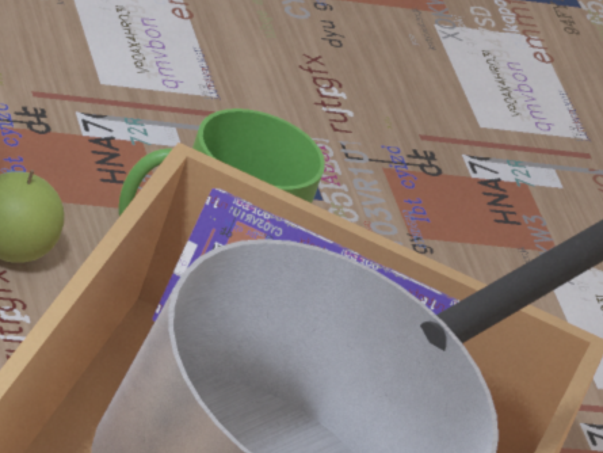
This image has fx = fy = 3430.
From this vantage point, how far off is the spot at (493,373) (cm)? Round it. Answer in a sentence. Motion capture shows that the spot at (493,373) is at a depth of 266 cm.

It's 266 cm away.

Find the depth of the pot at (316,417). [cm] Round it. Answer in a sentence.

That's 247 cm.

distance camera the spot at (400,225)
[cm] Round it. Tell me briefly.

294 cm.

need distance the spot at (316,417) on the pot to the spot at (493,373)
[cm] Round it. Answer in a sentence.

It comes to 23 cm.

